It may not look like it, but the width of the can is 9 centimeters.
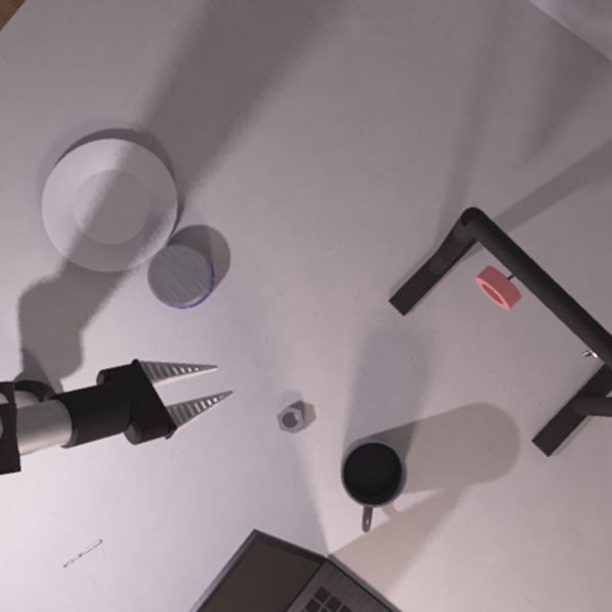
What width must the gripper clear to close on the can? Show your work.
Real size ≈ 9.0 cm (your figure)
Answer: 9.0 cm
